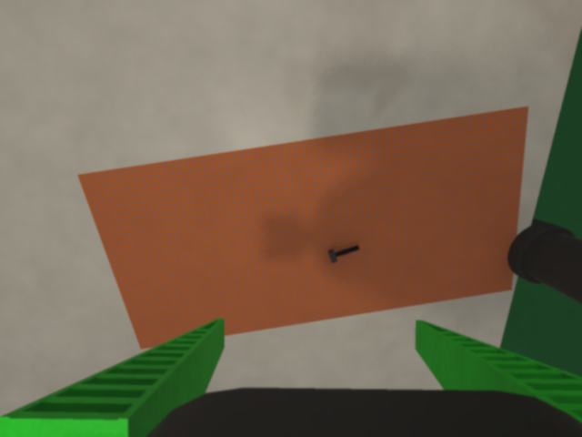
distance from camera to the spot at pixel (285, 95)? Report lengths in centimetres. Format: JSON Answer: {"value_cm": 33.9}
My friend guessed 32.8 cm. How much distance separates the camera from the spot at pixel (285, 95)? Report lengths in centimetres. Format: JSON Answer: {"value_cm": 33.9}
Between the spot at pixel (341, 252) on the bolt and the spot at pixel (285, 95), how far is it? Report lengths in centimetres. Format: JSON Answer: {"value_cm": 21.8}
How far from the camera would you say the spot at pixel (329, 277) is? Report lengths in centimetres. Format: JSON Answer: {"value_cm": 41}
